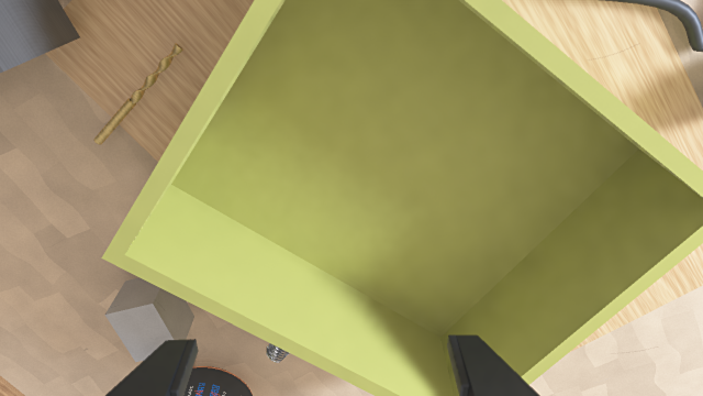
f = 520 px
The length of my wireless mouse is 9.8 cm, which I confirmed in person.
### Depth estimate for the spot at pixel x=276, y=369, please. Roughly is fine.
~37 cm

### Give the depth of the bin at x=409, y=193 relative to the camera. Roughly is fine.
~30 cm

